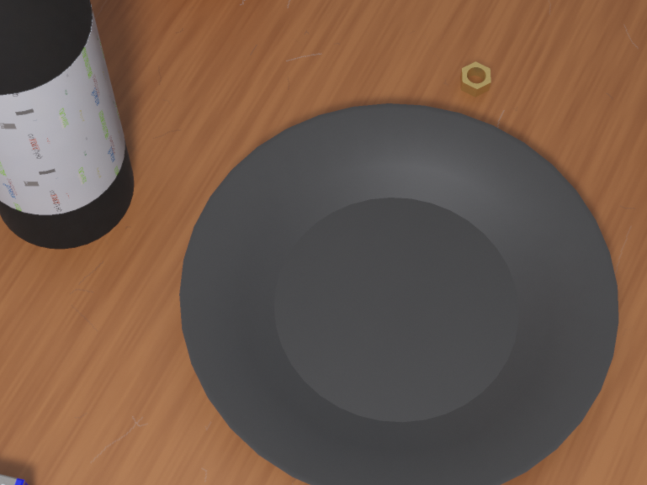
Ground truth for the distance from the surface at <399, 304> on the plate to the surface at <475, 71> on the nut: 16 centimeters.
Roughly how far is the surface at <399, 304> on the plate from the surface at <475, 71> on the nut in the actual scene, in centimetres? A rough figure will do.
16 centimeters
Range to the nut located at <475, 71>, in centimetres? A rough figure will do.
76 centimeters
